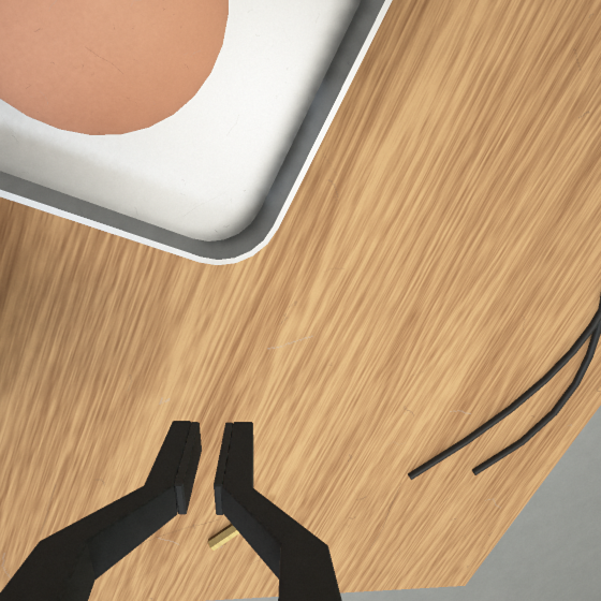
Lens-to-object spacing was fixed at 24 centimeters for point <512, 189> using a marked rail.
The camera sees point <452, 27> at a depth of 19 centimeters.
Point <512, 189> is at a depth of 24 centimeters.
